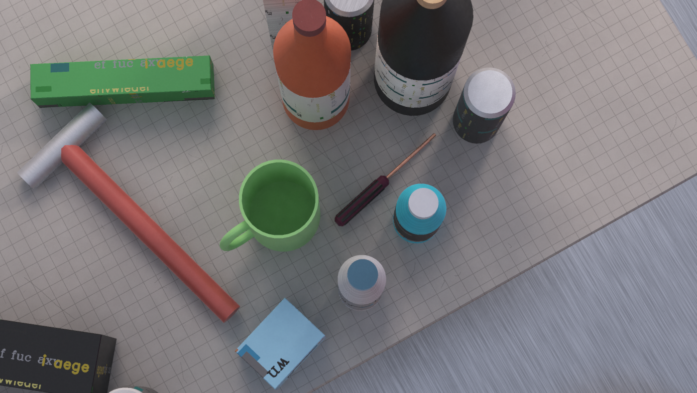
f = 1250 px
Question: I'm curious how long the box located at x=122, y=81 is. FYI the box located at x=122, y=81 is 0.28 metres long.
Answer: The overall length of the box located at x=122, y=81 works out to 0.28 metres.

